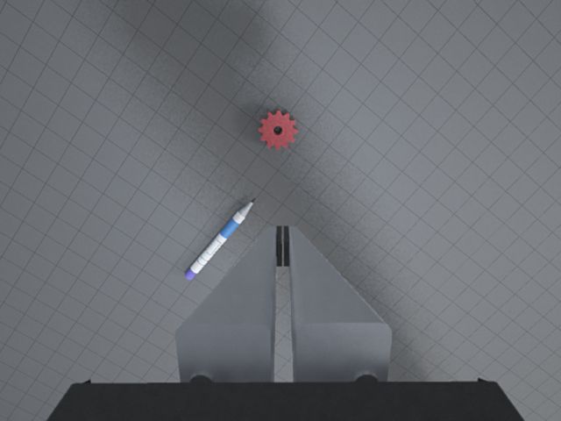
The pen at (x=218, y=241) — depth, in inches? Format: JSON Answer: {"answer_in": 16.9}
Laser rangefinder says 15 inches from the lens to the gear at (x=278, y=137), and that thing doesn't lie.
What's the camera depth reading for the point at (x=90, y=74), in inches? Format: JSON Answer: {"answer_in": 14.6}
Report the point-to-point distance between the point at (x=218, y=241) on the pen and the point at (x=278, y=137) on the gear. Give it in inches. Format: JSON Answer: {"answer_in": 5.2}
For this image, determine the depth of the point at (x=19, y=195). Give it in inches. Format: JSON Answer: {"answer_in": 16}
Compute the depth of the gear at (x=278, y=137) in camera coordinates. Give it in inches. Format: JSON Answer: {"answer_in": 15}
